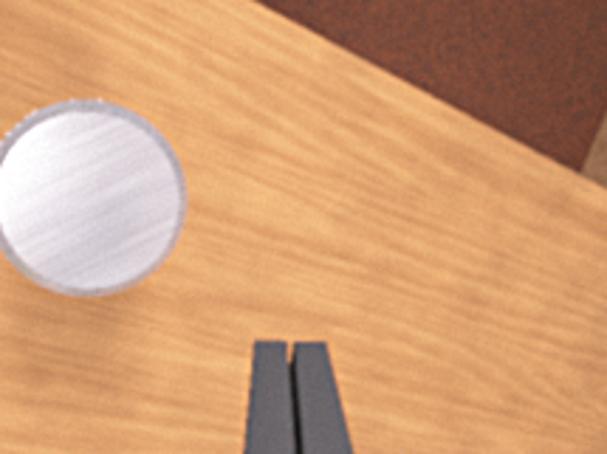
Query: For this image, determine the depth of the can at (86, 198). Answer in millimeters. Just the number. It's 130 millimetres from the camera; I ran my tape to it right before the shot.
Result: 130
